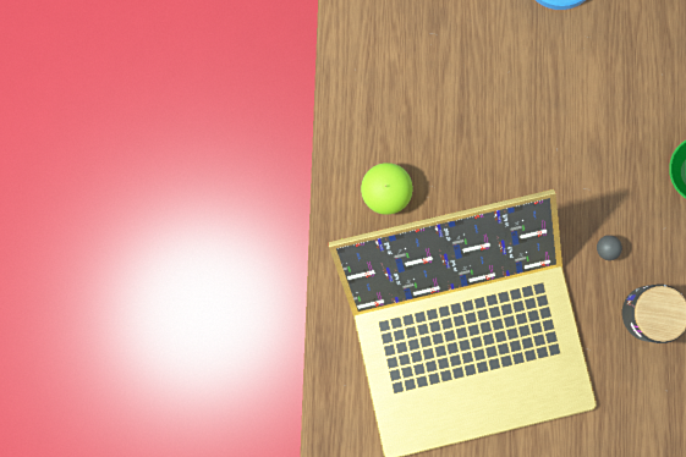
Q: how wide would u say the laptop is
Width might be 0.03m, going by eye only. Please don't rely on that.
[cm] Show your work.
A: Depth: about 195.1 cm
Edge pixels: (361, 350), (570, 299)
Span in pixels = sqrt((570 - 361)^2 + (350 - 299)^2) = 215 px
Focal length: about 1260 px
Real span = depth * span in pixels / focal length = 195.1 * 215 / 1260 = 33.3 cm
